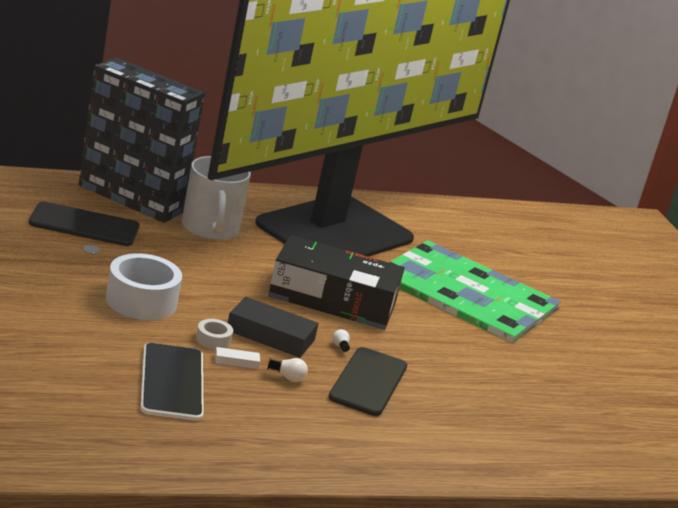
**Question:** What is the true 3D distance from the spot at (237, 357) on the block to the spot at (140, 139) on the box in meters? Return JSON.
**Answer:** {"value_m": 0.46}

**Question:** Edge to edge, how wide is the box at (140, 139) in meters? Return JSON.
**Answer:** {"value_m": 0.17}

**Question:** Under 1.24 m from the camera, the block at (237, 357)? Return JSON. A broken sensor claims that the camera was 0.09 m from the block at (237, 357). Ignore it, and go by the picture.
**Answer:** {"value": false}

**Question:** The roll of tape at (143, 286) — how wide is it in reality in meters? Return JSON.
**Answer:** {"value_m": 0.1}

